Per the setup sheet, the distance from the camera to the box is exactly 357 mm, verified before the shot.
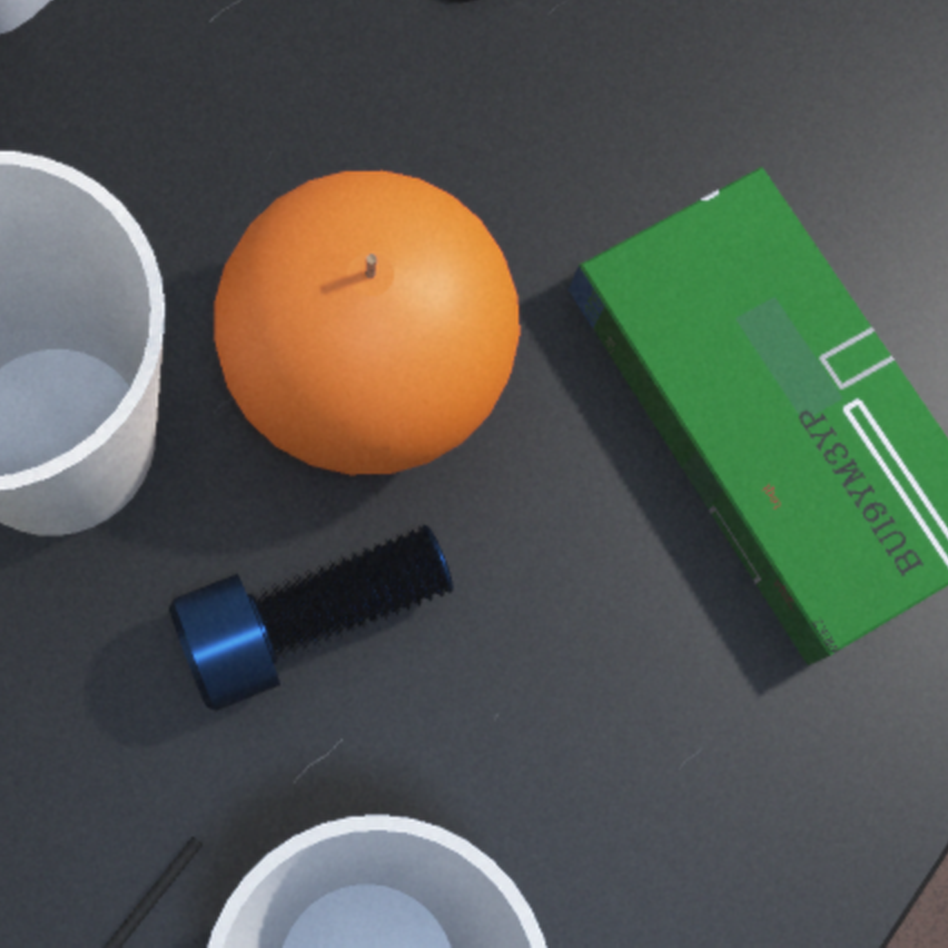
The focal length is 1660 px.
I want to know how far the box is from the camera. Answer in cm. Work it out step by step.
Distance from the camera ~ 35.7 cm (as stated)
There's nothing to calculate: the depth is 35.7 cm.
